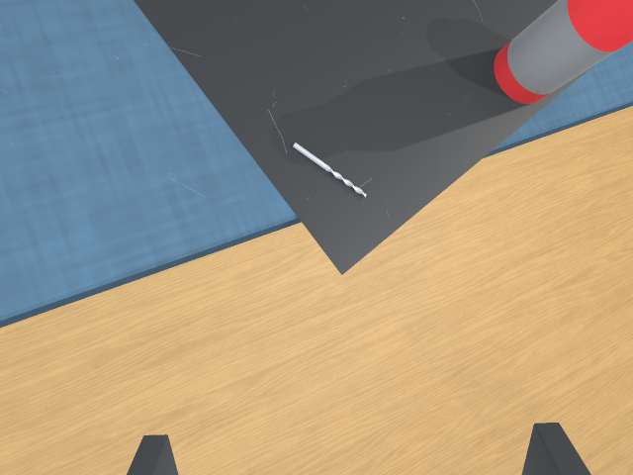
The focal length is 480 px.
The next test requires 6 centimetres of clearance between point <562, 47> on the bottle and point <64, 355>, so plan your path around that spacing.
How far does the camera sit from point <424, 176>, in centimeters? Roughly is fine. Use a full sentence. Along the camera's viewing axis, point <424, 176> is 32 centimetres out.
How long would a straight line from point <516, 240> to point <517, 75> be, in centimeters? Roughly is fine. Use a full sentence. The distance from point <516, 240> to point <517, 75> is 119 centimetres.
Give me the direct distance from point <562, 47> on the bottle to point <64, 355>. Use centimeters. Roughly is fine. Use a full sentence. The straight-line distance between point <562, 47> on the bottle and point <64, 355> is 106 centimetres.
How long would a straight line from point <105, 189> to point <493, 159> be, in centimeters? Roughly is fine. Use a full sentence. Point <105, 189> and point <493, 159> are 138 centimetres apart.
